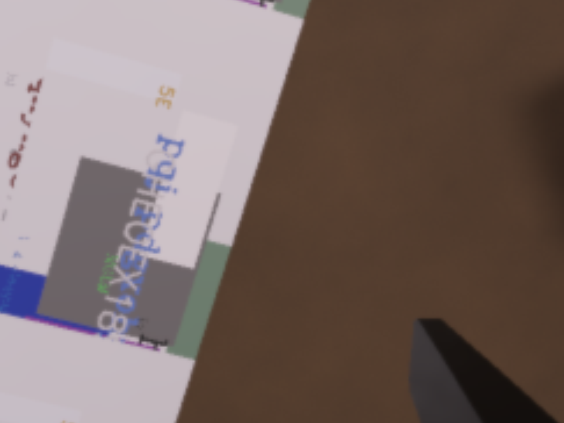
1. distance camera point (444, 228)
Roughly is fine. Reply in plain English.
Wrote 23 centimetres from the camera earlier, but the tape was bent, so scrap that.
In camera coordinates, point (444, 228) has a depth of 32 centimetres.
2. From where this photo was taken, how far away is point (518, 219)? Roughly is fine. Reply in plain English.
The z-distance from the camera to point (518, 219) is 32 centimetres.
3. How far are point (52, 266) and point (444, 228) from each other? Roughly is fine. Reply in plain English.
The segment joining point (52, 266) and point (444, 228) has a length of 13 centimetres.
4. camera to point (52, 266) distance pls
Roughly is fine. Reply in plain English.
Along the camera's viewing axis, point (52, 266) is 29 centimetres out.
